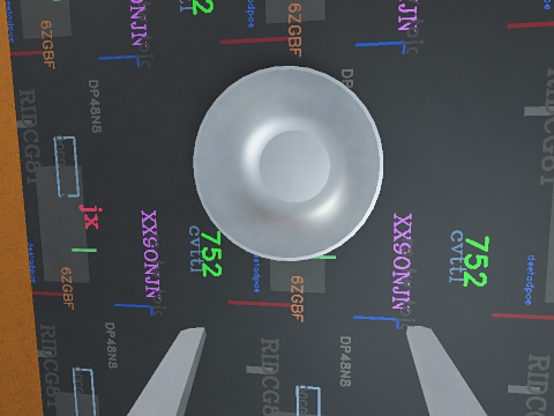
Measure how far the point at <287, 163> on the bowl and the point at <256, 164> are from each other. 3.2 centimeters
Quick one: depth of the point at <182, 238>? 38.9 centimeters
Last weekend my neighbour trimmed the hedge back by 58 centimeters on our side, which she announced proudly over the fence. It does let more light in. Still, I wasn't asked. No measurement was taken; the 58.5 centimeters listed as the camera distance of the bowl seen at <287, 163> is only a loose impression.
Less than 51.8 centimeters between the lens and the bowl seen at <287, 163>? yes
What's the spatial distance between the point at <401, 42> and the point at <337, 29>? 6.1 centimeters
